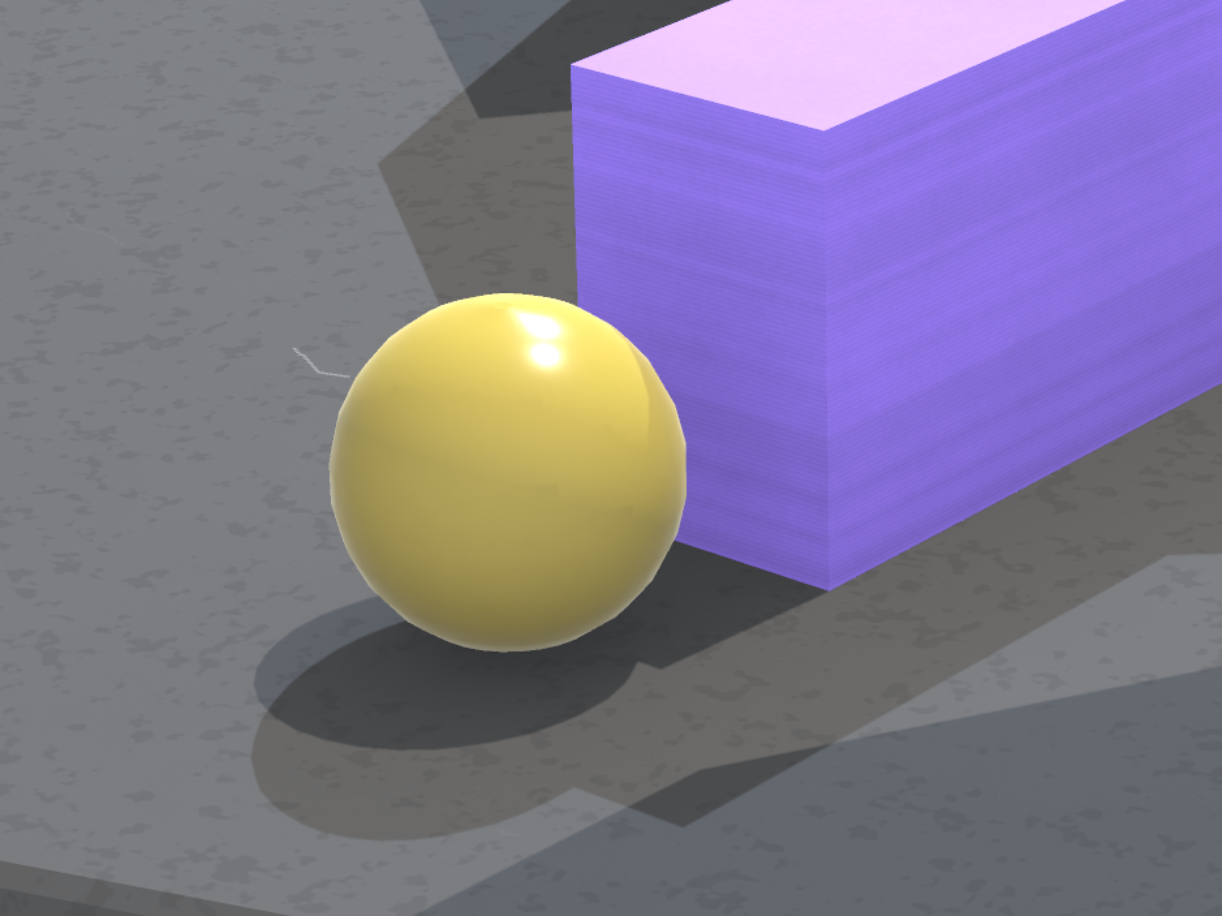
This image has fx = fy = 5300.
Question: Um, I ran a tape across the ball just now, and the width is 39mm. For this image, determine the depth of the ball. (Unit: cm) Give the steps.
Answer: Real size ~ 3.9 cm (as stated)
Edge pixels: (330, 472), (685, 472)
Apparent size = 685 - 330 = 355 px
Depth = focal length * real size / apparent size = 5300 * 3.9 / 355 = 58.2 cm
